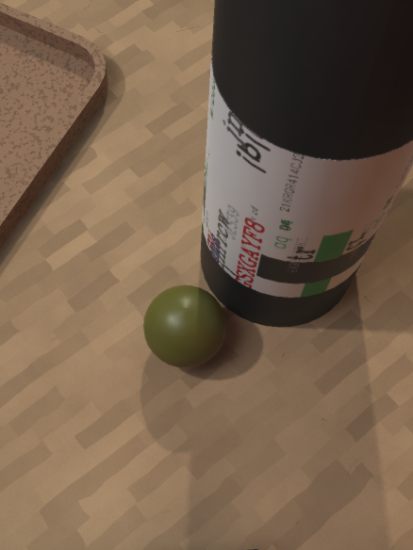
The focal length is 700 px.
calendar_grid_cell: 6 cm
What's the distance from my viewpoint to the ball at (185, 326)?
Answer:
34 cm
